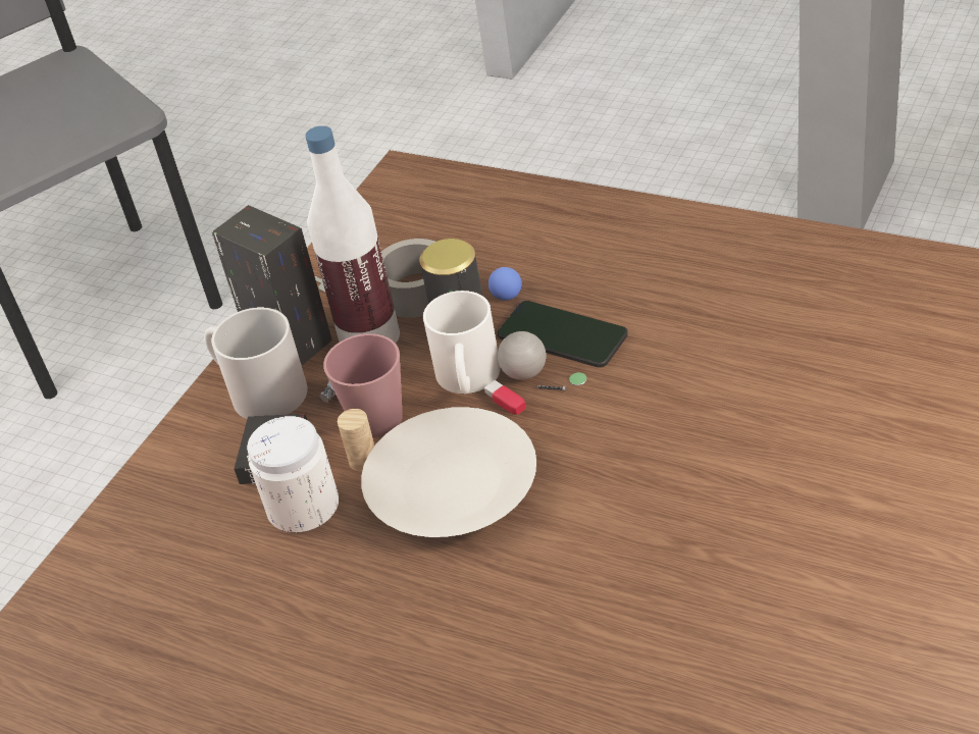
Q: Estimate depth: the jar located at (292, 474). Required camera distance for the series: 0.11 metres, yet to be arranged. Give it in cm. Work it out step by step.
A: Actual size ≈ 7.8 cm
Opposite edges: (257, 486), (328, 461)
Size in pixels = √((328 - 257)² + (486 - 461)²) = 75 px
Focal length ≈ 1470 px
Depth = focal length × actual size / size in pixels = 1470 × 7.8 / 75 = 152.9 cm
